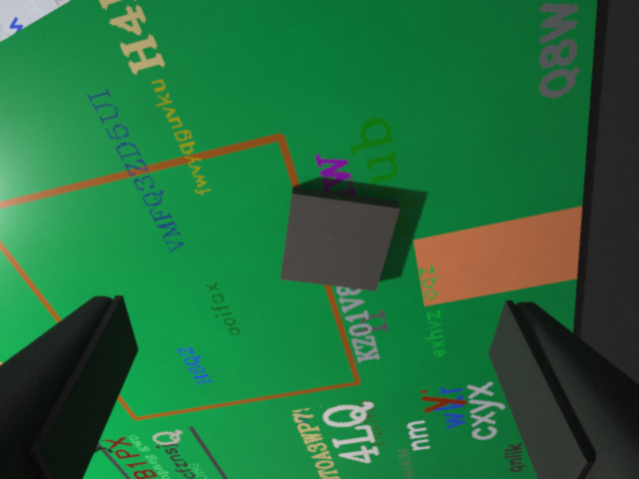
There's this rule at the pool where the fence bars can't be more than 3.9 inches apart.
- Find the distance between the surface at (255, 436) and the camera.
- The surface at (255, 436) sits about 11.7 inches away.
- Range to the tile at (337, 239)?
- Roughly 8 inches.
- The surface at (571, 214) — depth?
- 8 inches, roughly.
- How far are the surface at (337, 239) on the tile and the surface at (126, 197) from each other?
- They're about 3.7 inches apart.
